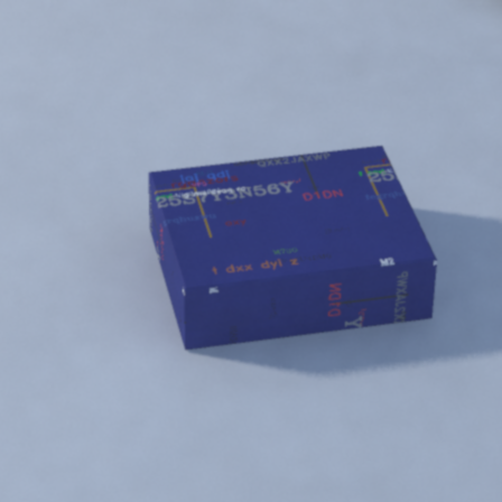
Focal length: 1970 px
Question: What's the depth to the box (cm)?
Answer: The box sits about 66.4 cm away.

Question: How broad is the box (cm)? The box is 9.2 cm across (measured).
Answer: 9.2 cm

